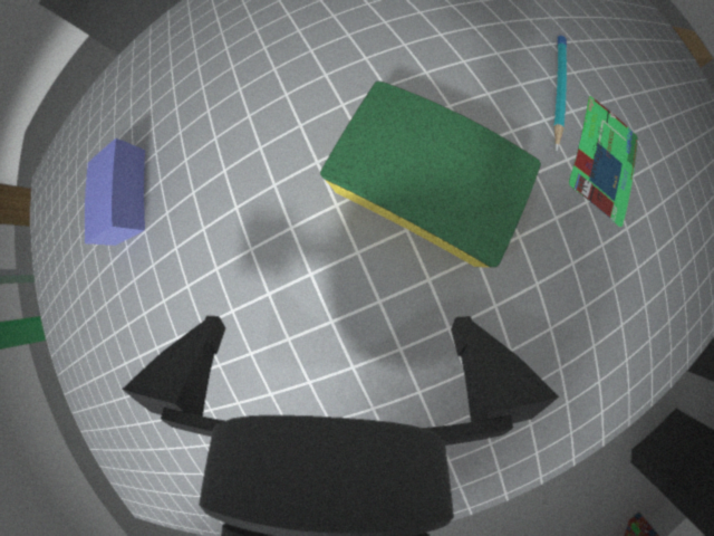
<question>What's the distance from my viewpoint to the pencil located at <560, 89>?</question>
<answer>12.7 centimeters</answer>
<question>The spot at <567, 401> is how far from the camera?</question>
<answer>13.6 centimeters</answer>
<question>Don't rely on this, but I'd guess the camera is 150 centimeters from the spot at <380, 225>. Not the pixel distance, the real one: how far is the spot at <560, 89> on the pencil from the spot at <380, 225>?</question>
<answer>15.9 centimeters</answer>
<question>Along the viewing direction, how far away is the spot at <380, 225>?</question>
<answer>15.3 centimeters</answer>
